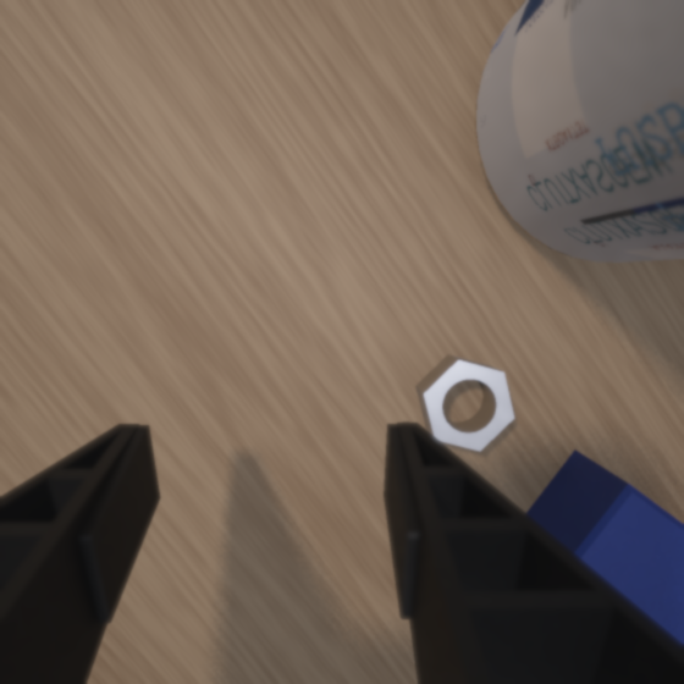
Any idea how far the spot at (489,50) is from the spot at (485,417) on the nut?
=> 8.6 centimeters.
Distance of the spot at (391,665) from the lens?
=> 14.7 centimeters.
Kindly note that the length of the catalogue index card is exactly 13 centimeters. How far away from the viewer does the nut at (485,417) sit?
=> 13.5 centimeters.
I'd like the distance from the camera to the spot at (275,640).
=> 14.4 centimeters.
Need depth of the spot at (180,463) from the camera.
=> 13.8 centimeters.
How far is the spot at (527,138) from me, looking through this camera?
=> 10.4 centimeters.
